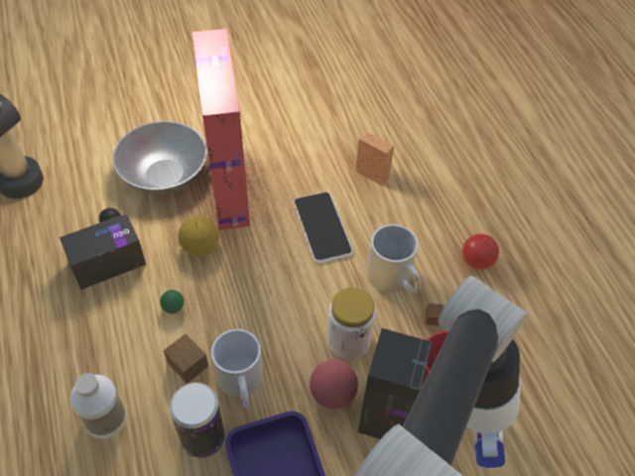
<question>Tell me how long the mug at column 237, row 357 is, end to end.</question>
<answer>10.3 centimetres</answer>
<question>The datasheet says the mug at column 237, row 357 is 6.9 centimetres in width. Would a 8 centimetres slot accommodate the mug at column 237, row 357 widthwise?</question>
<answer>yep</answer>
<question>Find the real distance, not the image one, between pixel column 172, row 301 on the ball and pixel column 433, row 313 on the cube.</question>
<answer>42.8 centimetres</answer>
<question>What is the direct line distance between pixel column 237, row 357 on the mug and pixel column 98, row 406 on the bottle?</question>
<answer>23.6 centimetres</answer>
